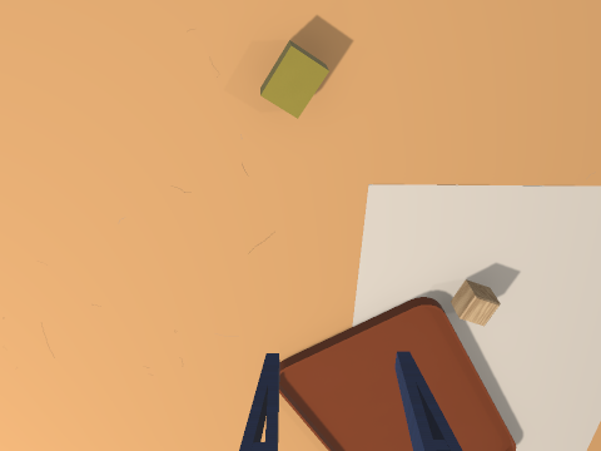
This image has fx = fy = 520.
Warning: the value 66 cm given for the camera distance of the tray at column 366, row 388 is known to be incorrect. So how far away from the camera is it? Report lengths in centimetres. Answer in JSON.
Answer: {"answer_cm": 48.9}
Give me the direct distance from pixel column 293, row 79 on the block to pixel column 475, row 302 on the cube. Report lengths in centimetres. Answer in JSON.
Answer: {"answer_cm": 23.1}
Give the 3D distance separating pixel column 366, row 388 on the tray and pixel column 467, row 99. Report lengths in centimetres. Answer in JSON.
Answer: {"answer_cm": 28}
